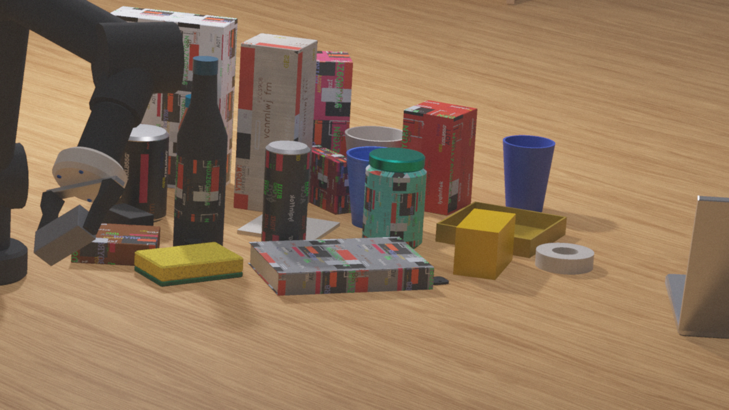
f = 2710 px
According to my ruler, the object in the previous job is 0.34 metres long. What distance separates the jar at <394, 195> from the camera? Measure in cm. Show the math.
Real size: about 11.0 cm
Edge pixels: (392, 237), (397, 147)
Apparent size = sqrt((397 - 392)^2 + (237 - 147)^2) = 90 px
Depth = focal length * real size / apparent size = 2710 * 11.0 / 90 = 331.2 cm
